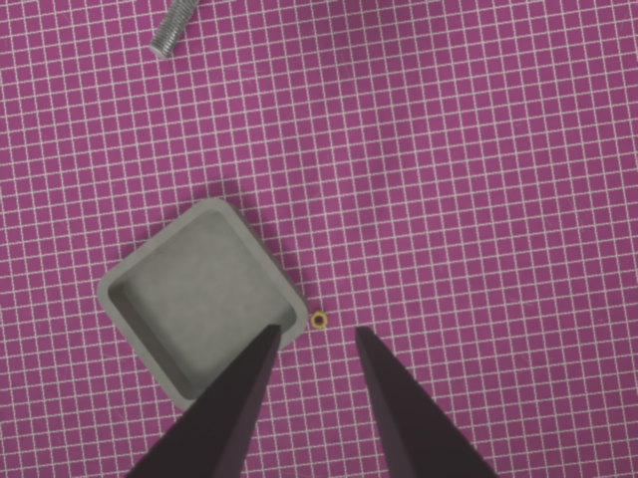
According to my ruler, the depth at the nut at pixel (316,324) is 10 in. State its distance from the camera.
10 in
